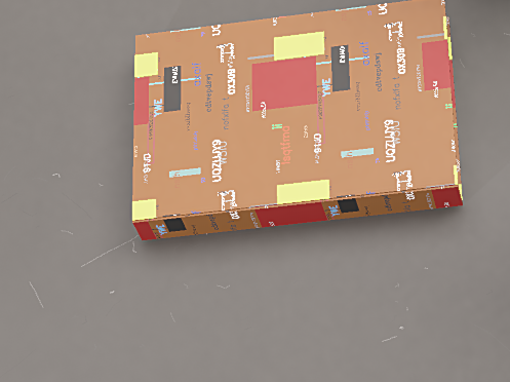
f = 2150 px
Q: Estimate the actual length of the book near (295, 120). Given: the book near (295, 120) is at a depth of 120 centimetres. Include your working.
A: Distance from the camera ≈ 120.0 cm (from the question)
Opposite edges: (133, 135), (455, 100)
Span in pixels = sqrt((455 - 133)^2 + (135 - 100)^2) = 324 px
Physical span = distance from the camera * span in pixels / focal length = 120.0 * 324 / 2150 = 18.1 cm
